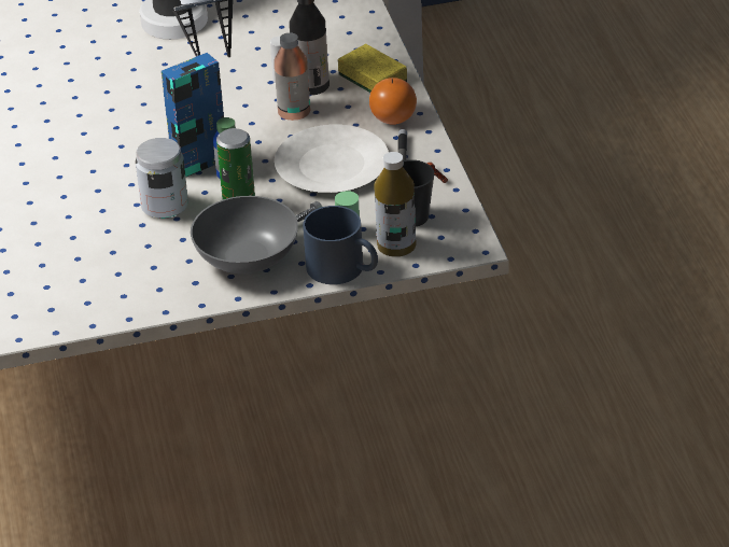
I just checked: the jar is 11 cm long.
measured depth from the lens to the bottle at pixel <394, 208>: 282 cm
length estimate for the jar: 11 cm
